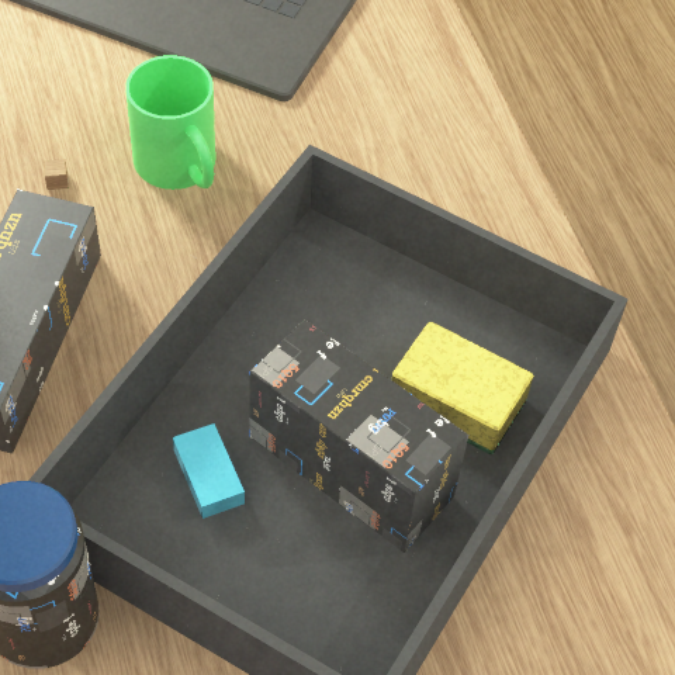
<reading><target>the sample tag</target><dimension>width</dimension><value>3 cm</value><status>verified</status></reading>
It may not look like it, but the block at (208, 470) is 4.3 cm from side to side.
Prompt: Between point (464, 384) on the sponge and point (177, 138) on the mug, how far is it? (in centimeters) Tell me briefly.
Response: 40.1 cm

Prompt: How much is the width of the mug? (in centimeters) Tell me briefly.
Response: 8.6 cm wide.

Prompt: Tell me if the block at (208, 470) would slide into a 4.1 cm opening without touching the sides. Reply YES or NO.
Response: NO.

